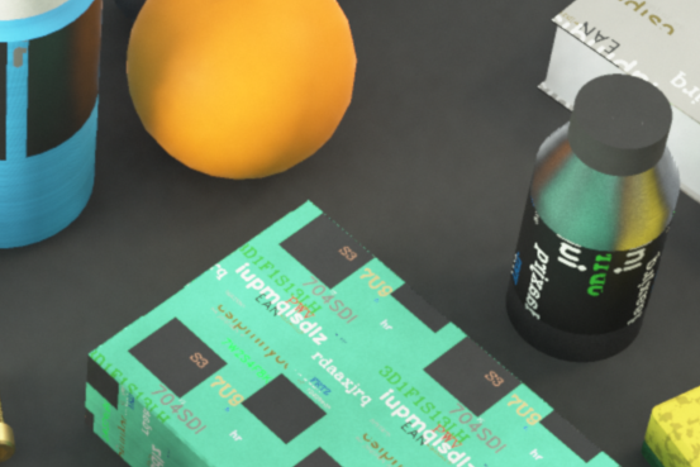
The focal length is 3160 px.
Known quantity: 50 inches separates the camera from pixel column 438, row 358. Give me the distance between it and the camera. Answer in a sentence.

The depth is 50 inches.

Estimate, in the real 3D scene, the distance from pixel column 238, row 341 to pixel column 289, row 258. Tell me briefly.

1.9 inches

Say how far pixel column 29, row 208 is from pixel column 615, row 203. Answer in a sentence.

I get 9.7 inches.

